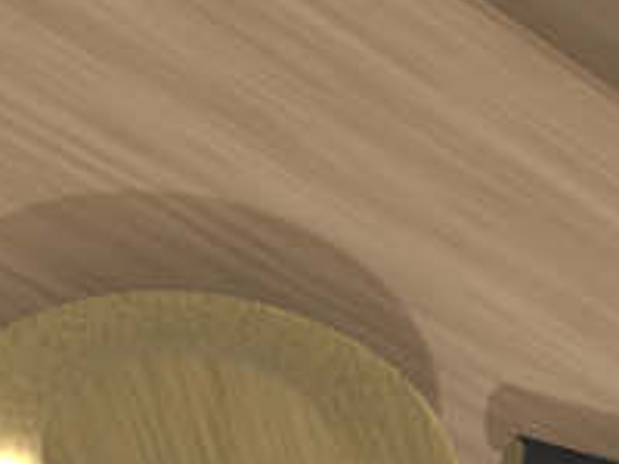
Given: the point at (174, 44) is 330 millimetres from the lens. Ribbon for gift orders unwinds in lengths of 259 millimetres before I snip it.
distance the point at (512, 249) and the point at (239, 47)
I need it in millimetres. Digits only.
77
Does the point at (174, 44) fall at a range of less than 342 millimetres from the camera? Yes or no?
Yes
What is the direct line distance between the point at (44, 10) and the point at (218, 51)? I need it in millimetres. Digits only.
35
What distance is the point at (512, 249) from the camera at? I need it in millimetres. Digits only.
361
